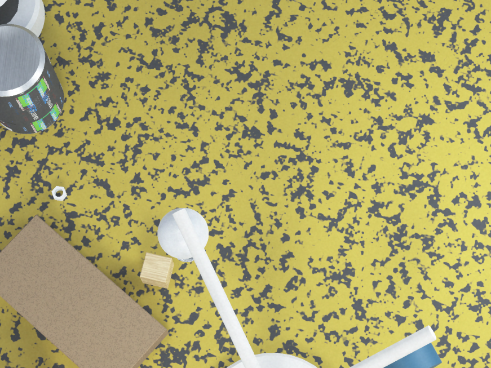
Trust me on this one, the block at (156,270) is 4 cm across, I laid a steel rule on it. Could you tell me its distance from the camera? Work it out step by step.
Real size ≈ 4.0 cm (as stated)
Endpoints: (142, 266), (171, 273)
Size in pixels = √((171 − 142)² + (273 − 266)²) = 30 px
Focal length ≈ 1070 px
Depth = focal length × real size ÷ size in pixels = 1070 × 4.0 ÷ 30 = 142.7 cm
